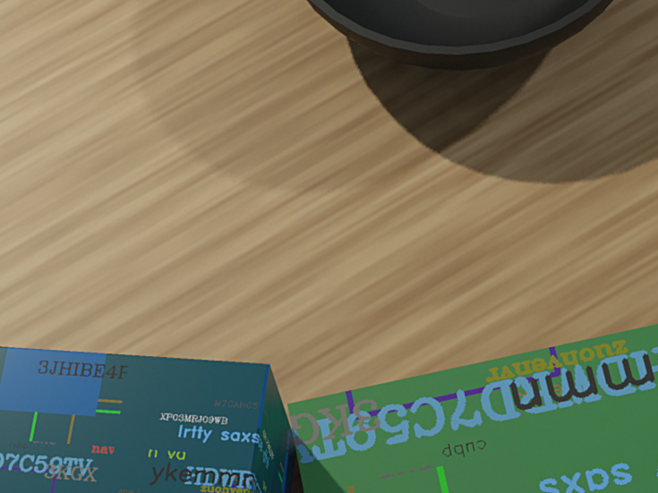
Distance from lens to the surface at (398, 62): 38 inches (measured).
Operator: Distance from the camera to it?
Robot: 38 inches
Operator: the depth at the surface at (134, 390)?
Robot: ~32.7 inches
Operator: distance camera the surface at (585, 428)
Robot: ~34 inches
